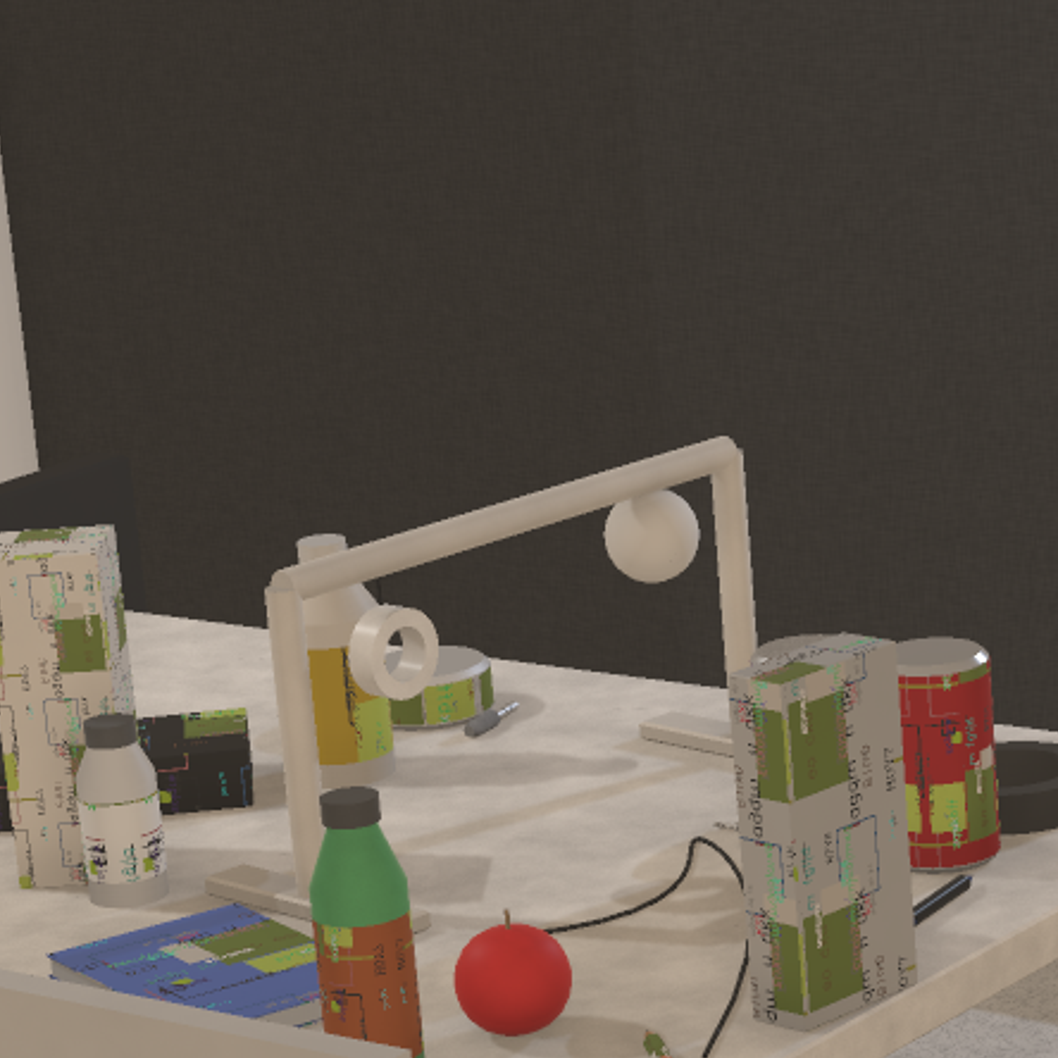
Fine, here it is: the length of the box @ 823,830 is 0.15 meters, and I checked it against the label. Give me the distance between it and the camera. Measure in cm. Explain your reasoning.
Real size ~ 15.0 cm (as stated)
Endpoints: (810, 644), (838, 1017)
Size in pixels = sqrt((838 - 810)**2 + (1017 - 644)**2) = 374 px
Focal length ~ 4630 px
Depth = focal length * real size / size in pixels = 4630 * 15.0 / 374 = 185.7 cm
